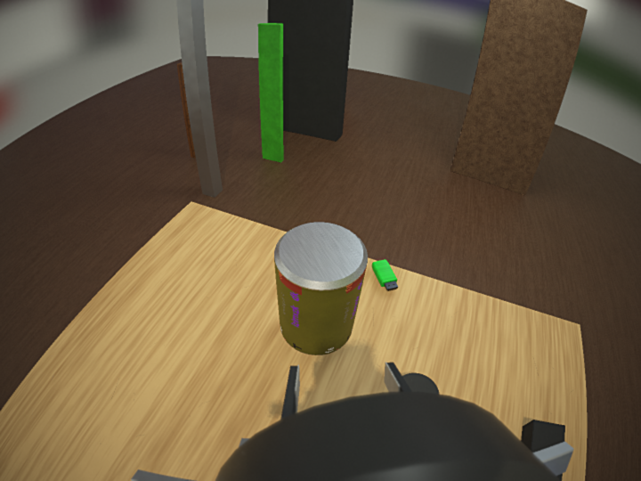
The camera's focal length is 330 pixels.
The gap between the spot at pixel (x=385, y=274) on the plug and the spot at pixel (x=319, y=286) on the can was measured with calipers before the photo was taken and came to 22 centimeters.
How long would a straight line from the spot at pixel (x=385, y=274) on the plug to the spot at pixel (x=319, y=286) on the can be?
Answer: 22 centimeters
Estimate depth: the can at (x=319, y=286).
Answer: The depth is 32 centimeters.
